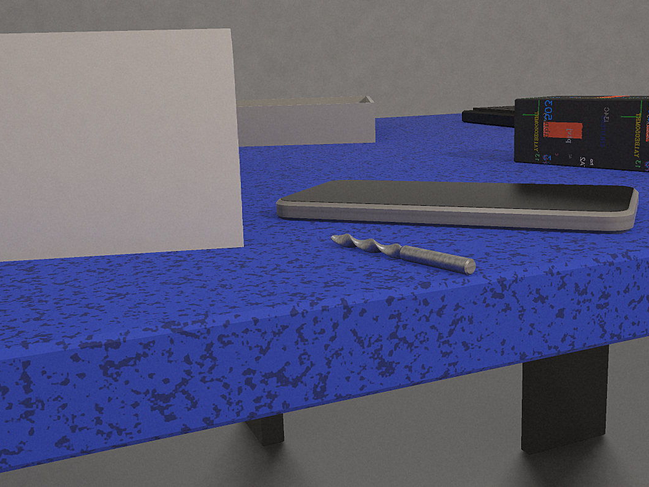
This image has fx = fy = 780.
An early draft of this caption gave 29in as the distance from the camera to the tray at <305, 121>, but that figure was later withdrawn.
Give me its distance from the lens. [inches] Roughly 26.7in from the viewpoint.
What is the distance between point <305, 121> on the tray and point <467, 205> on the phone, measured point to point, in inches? They're about 15.7in apart.
